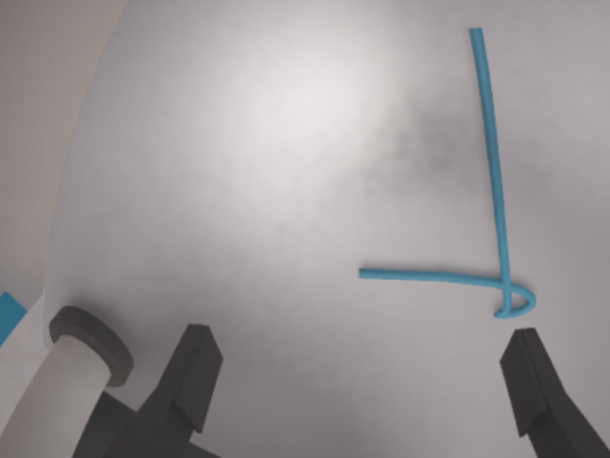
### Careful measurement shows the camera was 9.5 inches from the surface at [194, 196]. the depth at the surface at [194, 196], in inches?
9.5 inches

